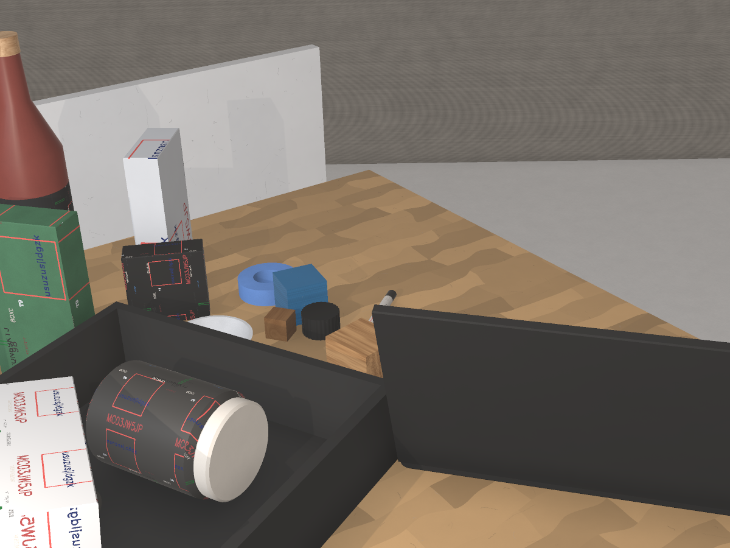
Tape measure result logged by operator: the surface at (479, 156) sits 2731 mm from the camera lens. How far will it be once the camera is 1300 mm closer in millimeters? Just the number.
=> 1431
